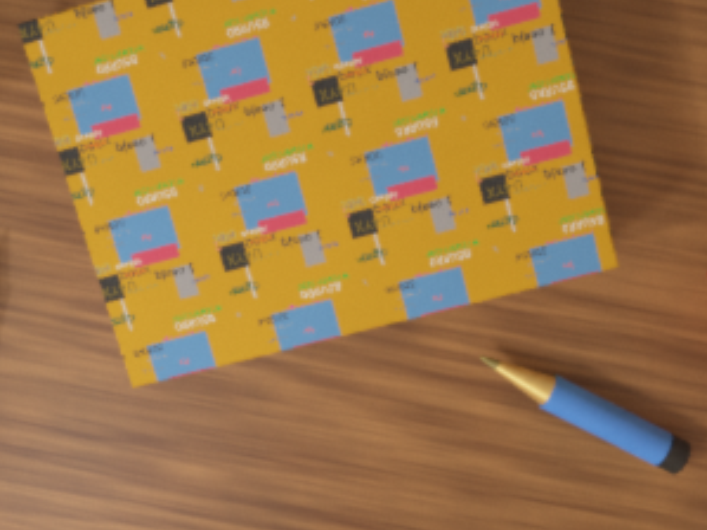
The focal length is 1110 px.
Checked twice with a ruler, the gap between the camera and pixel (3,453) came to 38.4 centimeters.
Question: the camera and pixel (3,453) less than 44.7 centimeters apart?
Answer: yes

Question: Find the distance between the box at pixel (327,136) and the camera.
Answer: 32.6 centimeters.

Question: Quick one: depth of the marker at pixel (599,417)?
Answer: It's 36 centimeters away.

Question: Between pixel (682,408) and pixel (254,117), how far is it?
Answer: I get 17.2 centimeters.

